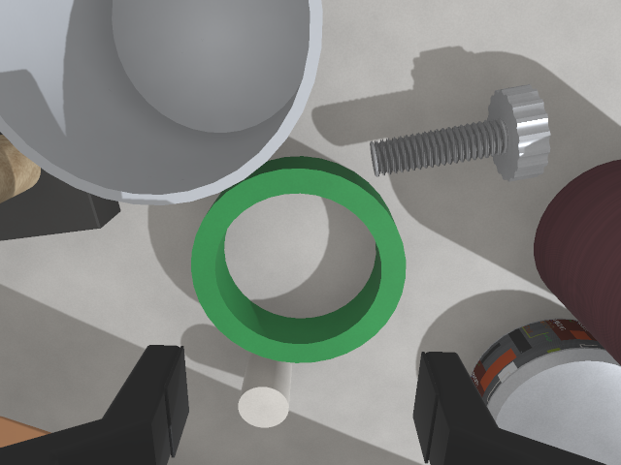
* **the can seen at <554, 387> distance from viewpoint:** 233 mm
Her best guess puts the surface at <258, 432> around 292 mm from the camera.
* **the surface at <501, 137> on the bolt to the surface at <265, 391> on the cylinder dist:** 157 mm
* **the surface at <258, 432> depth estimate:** 290 mm
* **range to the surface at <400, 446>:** 292 mm
